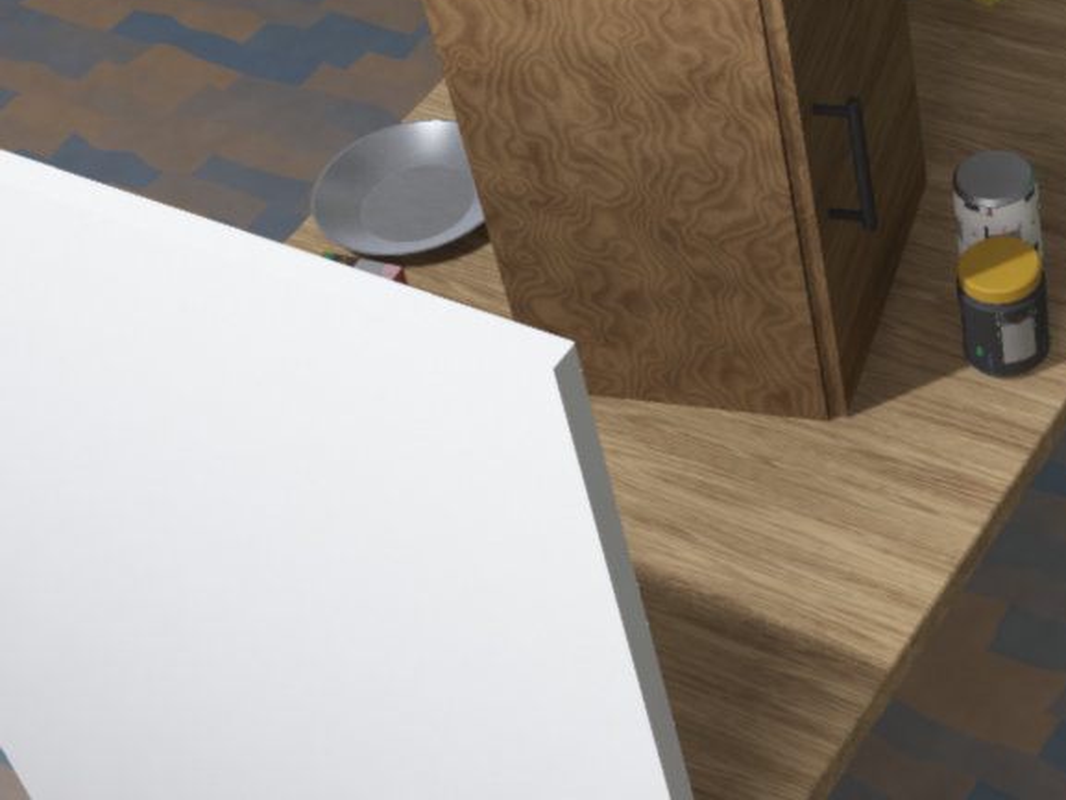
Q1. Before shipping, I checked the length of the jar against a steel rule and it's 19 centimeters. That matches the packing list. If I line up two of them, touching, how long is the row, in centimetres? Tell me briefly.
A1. That would be 38 centimeters.

